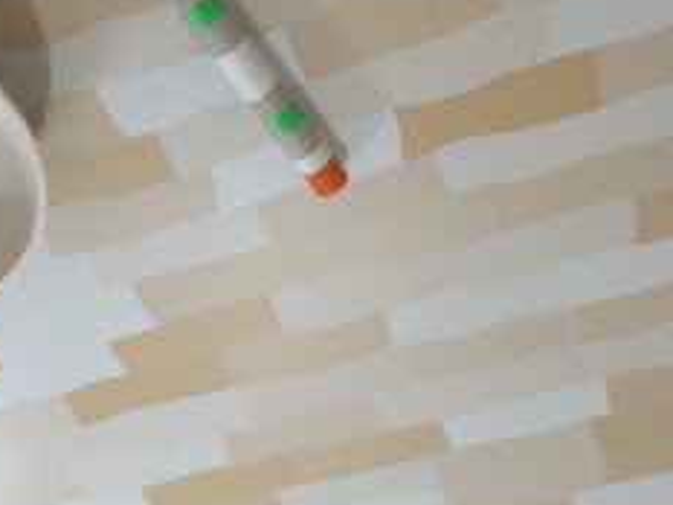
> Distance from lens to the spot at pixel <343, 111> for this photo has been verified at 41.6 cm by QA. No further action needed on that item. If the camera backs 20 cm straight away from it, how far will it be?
61.6 cm
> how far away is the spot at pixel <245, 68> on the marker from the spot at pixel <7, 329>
about 19.8 cm
